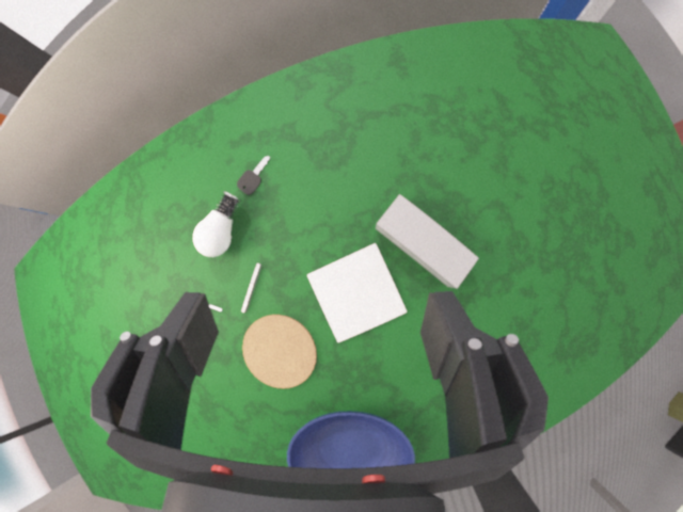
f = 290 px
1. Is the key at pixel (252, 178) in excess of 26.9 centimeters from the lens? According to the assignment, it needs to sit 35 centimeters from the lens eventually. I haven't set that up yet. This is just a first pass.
Yes.
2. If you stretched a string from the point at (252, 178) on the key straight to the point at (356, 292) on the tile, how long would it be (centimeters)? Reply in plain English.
Around 18.5 centimeters.
